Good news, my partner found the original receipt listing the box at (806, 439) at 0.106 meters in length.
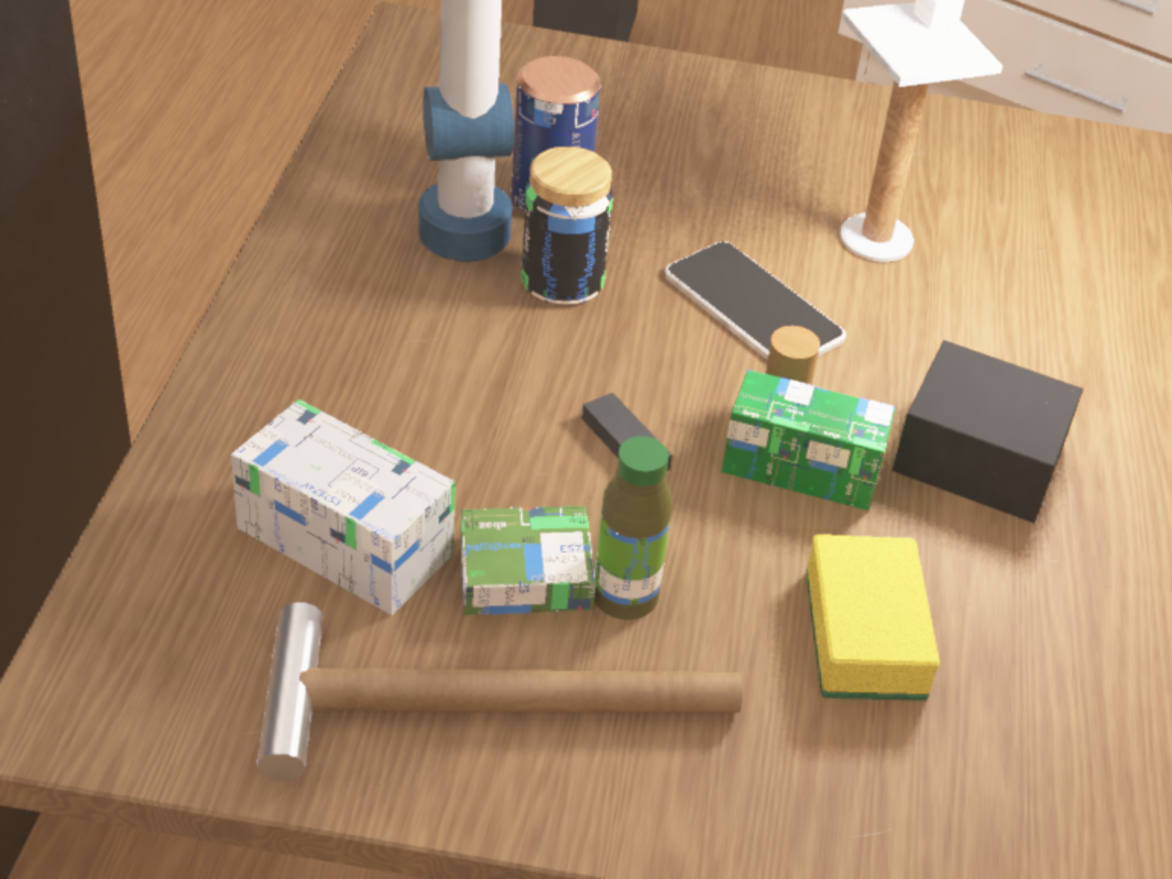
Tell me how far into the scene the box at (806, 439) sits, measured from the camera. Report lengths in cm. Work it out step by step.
Actual size = 10.6 cm, as given
Opposite edges: (731, 420), (881, 458)
Apparent size = √((881 − 731)² + (458 − 420)²) = 155 px
Focal length ≈ 1730 px
Depth = focal length × actual size ÷ apparent size = 1730 × 10.6 ÷ 155 = 118.3 cm
